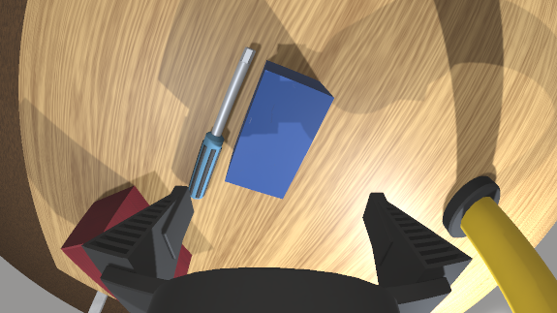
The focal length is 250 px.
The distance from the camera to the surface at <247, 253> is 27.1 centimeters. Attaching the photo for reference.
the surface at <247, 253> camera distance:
27.1 centimeters
